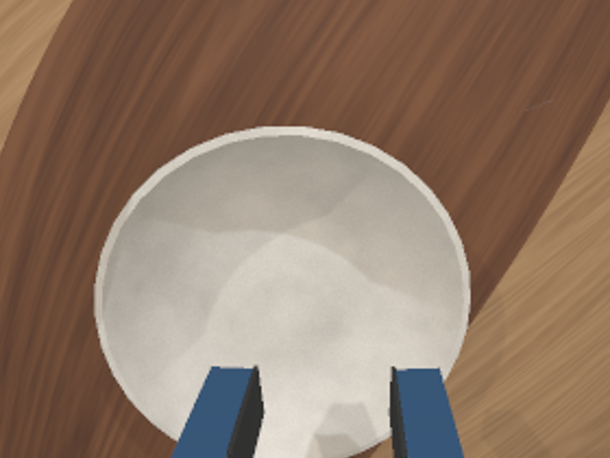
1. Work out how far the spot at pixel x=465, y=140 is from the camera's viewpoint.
18.8 cm or so.
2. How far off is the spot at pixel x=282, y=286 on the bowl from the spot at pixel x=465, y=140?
I get 10 cm.
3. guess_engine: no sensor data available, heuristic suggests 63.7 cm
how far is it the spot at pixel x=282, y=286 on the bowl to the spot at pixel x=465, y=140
~10 cm
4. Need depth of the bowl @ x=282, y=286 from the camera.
Around 19.4 cm.
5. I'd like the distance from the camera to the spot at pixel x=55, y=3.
Its depth is about 15.7 cm.
